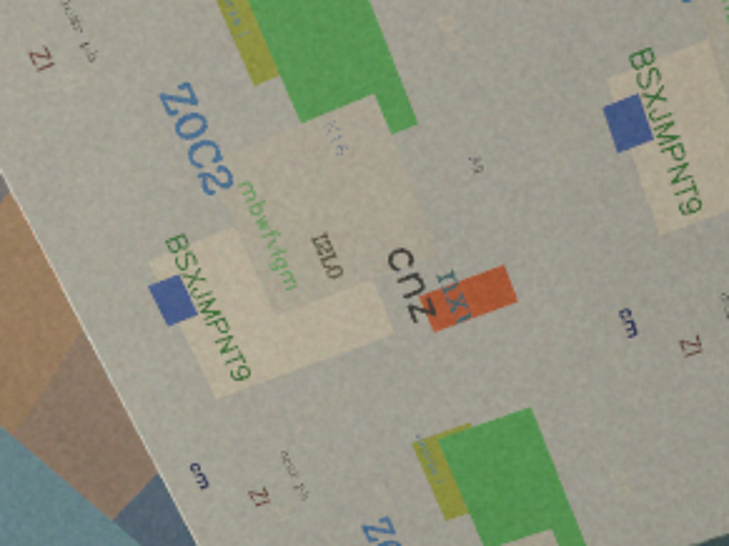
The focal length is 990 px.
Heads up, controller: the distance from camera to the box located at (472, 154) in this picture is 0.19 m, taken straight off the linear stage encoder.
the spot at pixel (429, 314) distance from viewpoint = 0.198 m
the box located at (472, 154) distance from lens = 0.19 m
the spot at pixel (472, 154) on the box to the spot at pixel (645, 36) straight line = 0.038 m
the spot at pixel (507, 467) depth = 0.203 m
